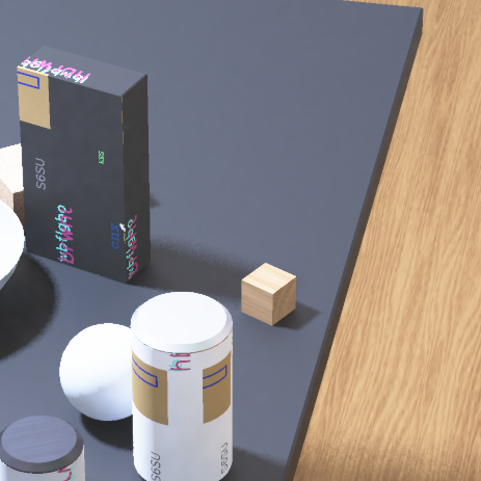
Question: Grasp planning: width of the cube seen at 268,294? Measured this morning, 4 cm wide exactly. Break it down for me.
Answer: True span = 4.0 cm (your figure)
No estimate is needed, so the answer is 4.0 cm.
